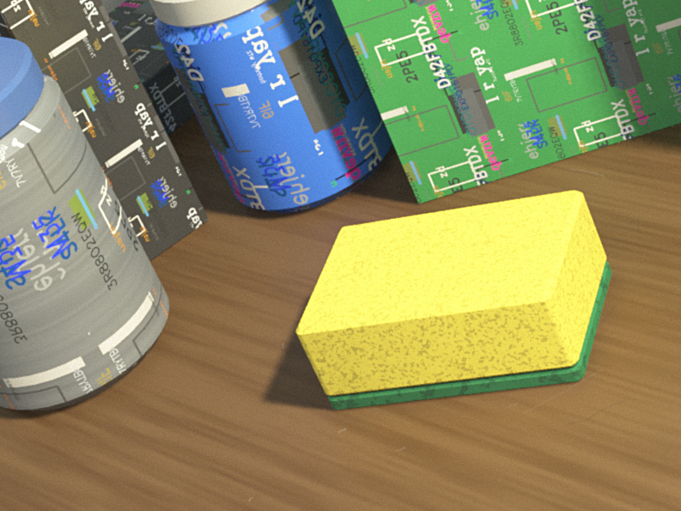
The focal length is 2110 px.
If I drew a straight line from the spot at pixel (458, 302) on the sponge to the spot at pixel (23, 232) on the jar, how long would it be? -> Between the spot at pixel (458, 302) on the sponge and the spot at pixel (23, 232) on the jar, the distance is 174 millimeters.
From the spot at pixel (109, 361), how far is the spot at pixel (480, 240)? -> In the real scene, the spot at pixel (109, 361) and the spot at pixel (480, 240) are separated by 166 millimeters, point to point.
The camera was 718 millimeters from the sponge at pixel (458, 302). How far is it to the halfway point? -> It works out to 359 millimeters.
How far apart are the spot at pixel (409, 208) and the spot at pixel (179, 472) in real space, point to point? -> The vector from the spot at pixel (409, 208) to the spot at pixel (179, 472) has a length of 159 millimeters.
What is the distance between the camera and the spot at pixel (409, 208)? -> The spot at pixel (409, 208) sits 857 millimeters from the camera.
